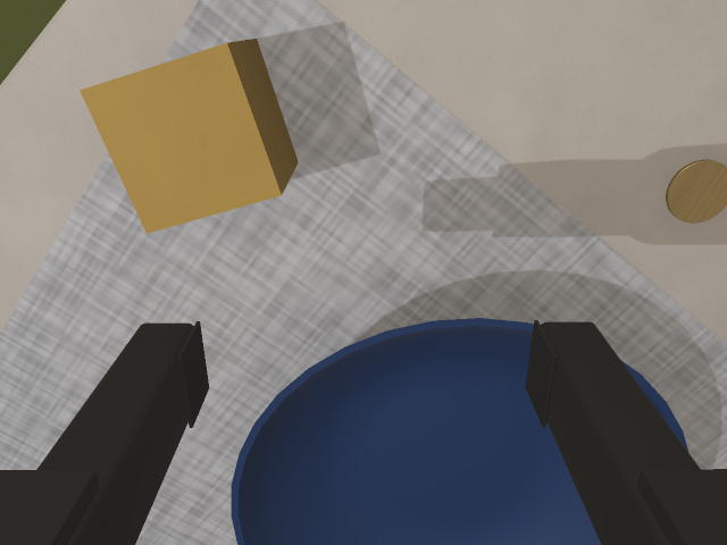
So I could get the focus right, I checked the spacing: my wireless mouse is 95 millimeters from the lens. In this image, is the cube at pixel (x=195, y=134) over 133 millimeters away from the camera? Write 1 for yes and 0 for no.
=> 1
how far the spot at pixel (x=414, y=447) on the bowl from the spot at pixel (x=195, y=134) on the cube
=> 170 millimeters
